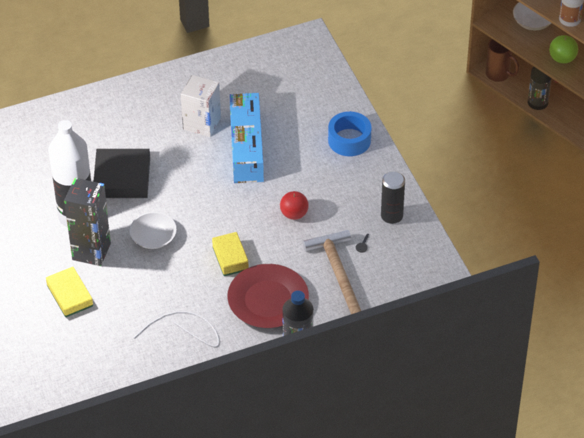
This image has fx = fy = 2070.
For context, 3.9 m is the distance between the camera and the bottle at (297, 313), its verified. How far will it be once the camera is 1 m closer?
2.9 m
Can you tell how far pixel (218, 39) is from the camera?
5.3 m
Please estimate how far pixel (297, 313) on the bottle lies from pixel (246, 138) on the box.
0.5 m
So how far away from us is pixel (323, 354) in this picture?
3.68 m
